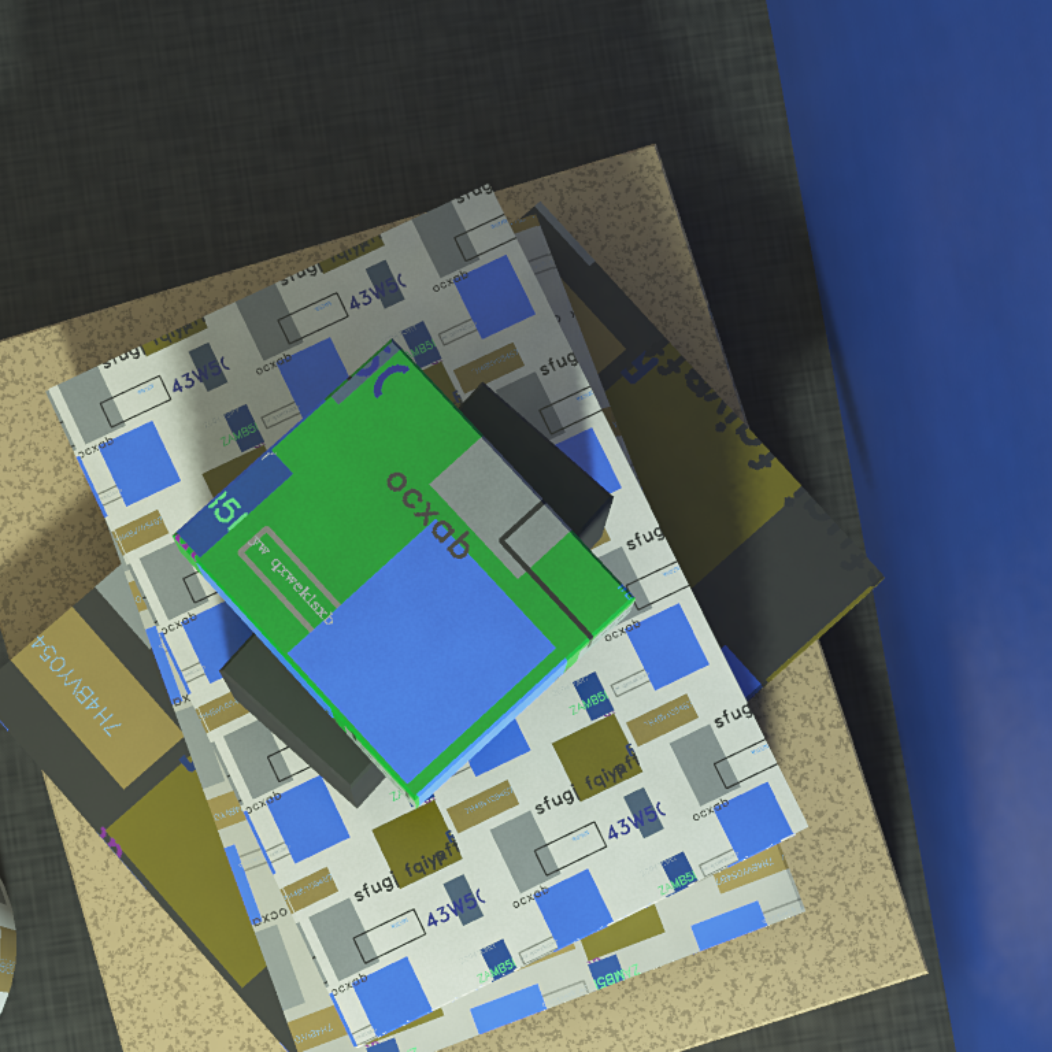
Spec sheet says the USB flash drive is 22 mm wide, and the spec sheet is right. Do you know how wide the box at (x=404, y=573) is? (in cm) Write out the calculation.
Distance from the camera ≈ 79.9 cm
Edges: (281, 437), (526, 704)
Size in the image = √((526 - 281)² + (704 - 437)²) = 362 px
Focal length ≈ 3340 px
Actual size = distance from the camera · size in the image / focal length = 79.9 · 362 / 3340 = 8.7 cm
